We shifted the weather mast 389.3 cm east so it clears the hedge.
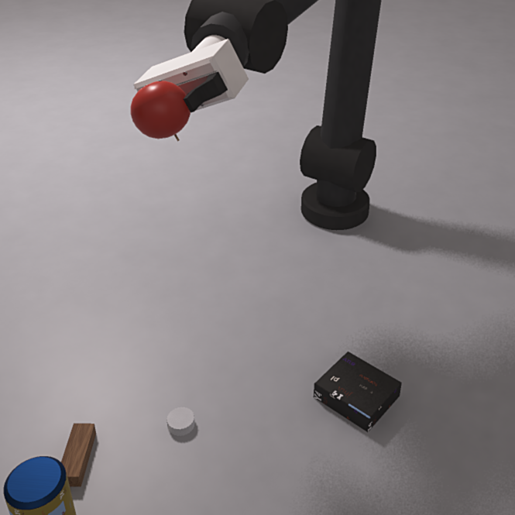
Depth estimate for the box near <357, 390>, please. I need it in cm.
It's about 82 cm away.
